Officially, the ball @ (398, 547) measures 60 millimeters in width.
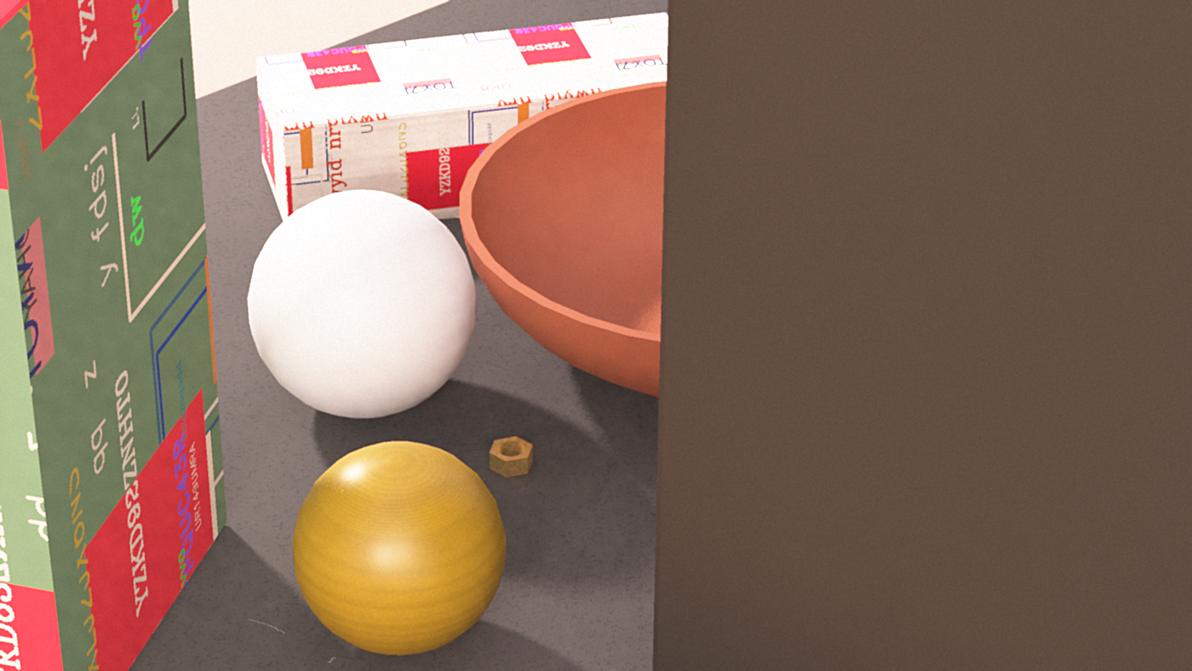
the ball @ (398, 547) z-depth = 799 millimeters
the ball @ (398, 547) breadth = 60 millimeters
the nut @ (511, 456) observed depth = 912 millimeters
